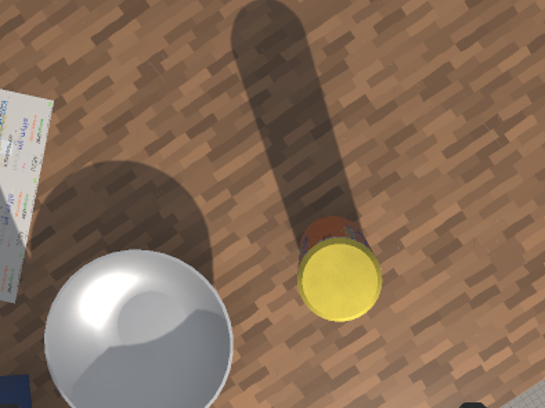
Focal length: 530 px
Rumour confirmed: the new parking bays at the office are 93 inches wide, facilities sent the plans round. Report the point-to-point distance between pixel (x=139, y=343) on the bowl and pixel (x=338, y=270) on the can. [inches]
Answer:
about 9.9 inches
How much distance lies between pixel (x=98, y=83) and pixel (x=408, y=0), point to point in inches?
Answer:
about 12.5 inches
